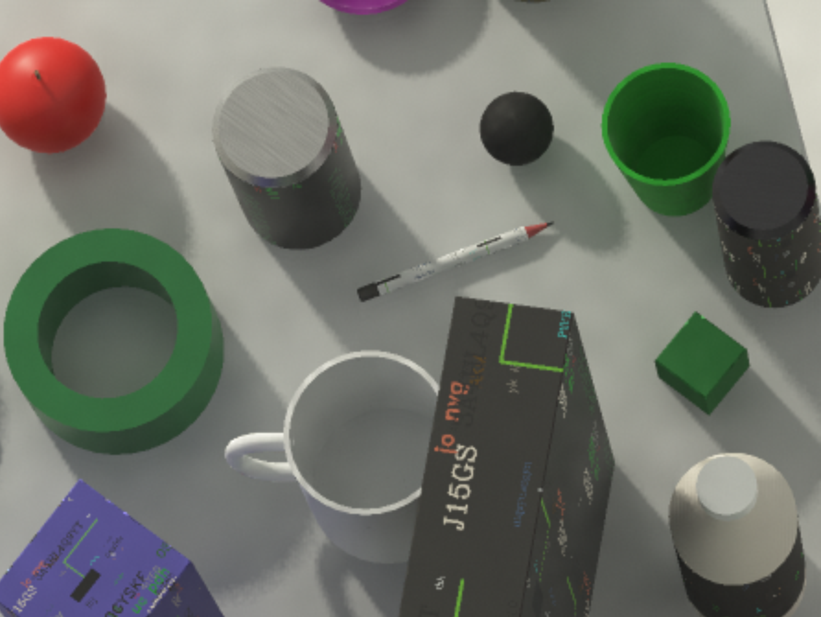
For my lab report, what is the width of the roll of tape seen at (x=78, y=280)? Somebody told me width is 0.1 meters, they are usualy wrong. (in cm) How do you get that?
Depth: about 311.1 cm
Opposite edges: (24, 395), (204, 287)
Apparent size = sqrt((204 - 24)^2 + (395 - 287)^2) = 210 px
Focal length: about 5830 px
True size = depth * apparent size / focal length = 311.1 * 210 / 5830 = 11.2 cm
